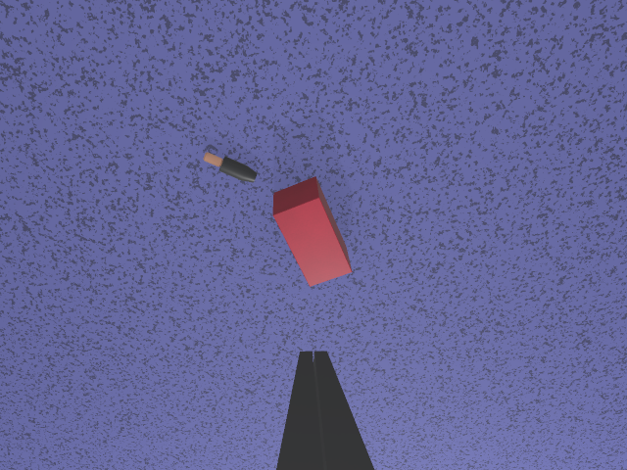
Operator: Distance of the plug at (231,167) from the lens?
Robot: Roughly 24.8 centimeters
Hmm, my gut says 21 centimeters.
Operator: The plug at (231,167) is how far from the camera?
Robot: Roughly 24.8 centimeters
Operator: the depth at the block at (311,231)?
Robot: Roughly 25 centimeters
